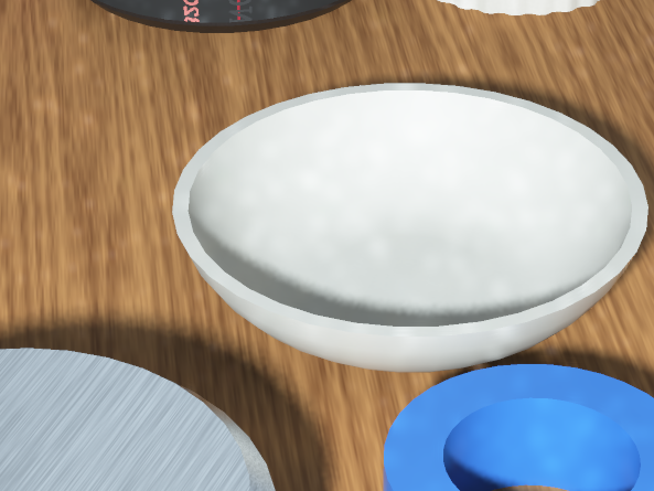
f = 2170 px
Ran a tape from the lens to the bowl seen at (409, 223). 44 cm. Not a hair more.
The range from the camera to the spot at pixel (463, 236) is 44 cm.
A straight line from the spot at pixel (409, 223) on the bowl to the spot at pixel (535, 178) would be 3 cm long.
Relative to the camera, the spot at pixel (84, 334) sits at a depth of 42 cm.
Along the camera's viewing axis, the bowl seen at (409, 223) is 44 cm out.
